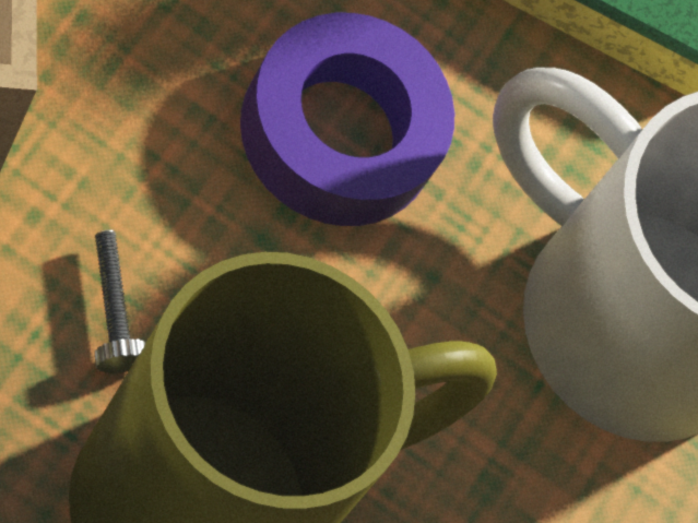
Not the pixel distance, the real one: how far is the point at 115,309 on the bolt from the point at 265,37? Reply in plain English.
approx 10.2cm
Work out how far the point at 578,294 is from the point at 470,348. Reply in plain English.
Just about 7.1cm.
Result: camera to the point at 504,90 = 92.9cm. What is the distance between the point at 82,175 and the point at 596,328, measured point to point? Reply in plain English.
Straight line: 14.7cm.
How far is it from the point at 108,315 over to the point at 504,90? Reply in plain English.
12.3cm
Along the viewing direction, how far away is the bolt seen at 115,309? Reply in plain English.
91.7cm from the camera.
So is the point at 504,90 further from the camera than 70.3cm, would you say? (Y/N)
Y
